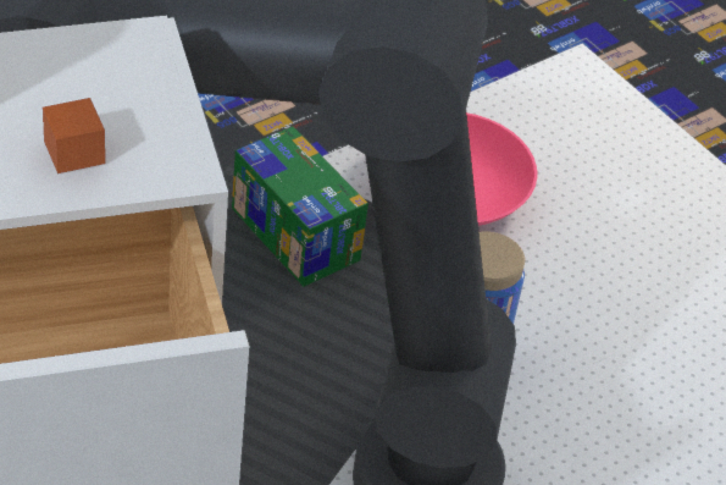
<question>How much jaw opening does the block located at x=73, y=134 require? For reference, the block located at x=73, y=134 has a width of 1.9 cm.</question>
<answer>1.9 cm</answer>
